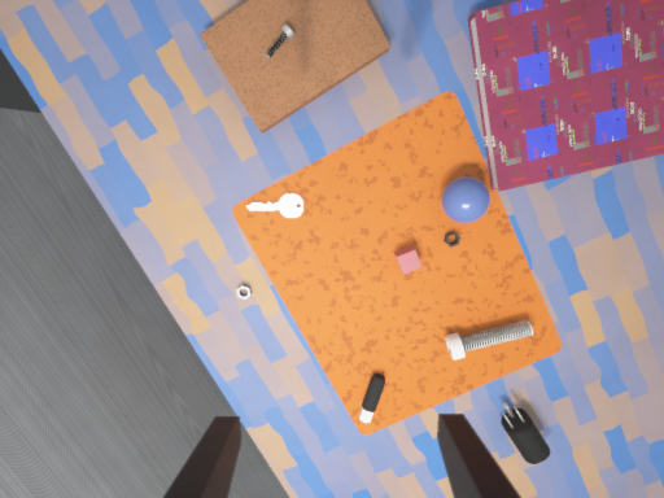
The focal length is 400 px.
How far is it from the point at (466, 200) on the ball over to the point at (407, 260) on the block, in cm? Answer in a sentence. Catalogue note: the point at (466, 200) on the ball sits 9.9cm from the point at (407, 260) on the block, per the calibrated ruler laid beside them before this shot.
That's given as 9.9cm.
